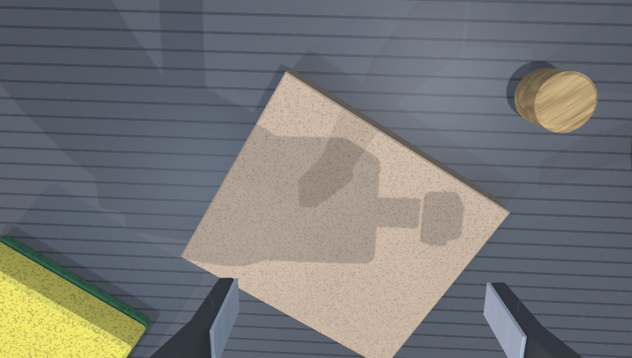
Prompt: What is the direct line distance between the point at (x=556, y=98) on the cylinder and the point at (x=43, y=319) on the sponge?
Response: They're about 10.9 inches apart.

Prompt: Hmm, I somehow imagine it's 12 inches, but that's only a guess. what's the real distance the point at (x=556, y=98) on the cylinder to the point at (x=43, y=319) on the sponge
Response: It comes to 10.9 inches.

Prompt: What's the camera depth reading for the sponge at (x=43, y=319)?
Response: Roughly 9.4 inches.

